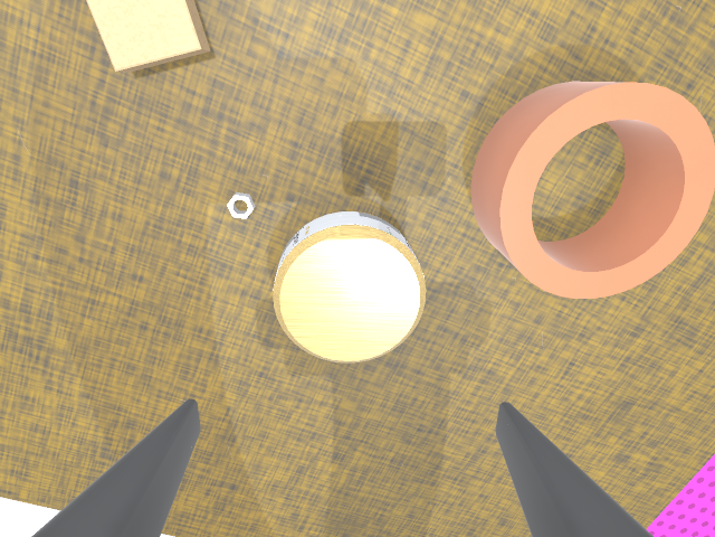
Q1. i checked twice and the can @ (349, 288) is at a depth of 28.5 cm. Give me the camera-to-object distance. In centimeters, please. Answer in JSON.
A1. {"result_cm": 28.5}

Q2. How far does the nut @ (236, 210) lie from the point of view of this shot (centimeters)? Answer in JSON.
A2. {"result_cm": 29.8}

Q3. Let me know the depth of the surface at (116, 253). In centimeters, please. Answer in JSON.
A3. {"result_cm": 30.8}

